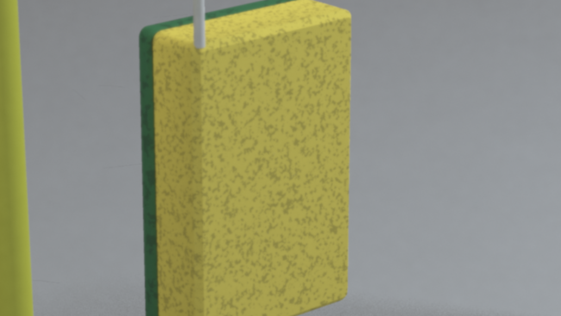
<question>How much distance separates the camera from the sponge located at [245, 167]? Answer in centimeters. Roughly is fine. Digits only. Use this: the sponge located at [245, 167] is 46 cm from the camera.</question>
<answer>46</answer>
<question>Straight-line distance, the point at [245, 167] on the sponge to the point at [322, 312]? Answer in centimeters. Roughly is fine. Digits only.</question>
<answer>32</answer>
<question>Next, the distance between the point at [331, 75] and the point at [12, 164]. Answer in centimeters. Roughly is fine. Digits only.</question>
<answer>9</answer>
